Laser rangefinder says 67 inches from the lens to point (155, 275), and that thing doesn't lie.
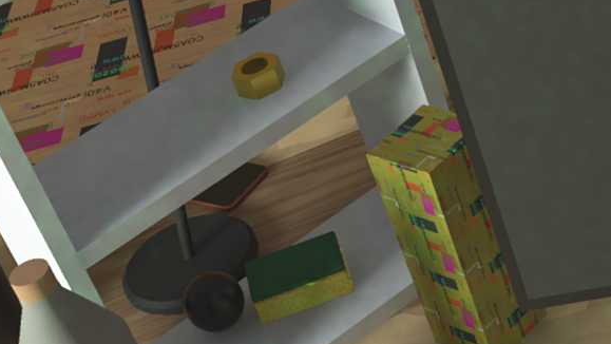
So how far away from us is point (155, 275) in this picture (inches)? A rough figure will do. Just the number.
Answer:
67
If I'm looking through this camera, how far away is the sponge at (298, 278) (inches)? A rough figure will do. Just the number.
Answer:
61
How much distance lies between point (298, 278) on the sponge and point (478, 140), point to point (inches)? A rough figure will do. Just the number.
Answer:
17
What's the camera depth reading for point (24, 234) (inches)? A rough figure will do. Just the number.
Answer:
54
